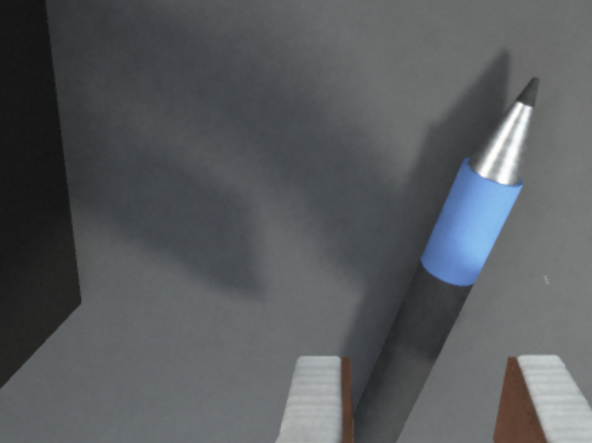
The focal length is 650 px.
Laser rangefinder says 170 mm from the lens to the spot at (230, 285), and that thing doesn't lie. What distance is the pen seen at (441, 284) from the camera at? 143 mm.
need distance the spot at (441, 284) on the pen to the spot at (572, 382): 34 mm.
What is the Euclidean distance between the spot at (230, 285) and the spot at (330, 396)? 56 mm.
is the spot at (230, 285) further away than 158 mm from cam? Yep.
